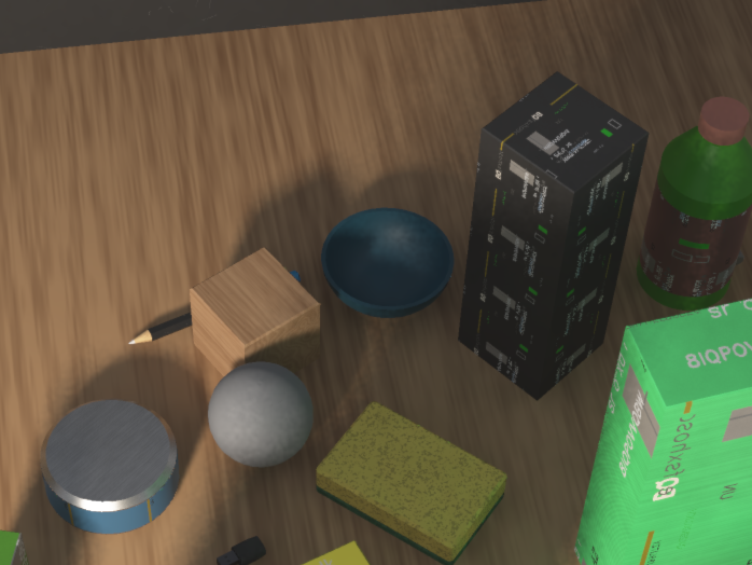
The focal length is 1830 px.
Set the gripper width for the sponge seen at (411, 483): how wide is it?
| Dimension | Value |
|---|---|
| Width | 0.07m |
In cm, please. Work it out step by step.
Real size = 7.0 cm (from the question)
So the width is 7.0 cm.
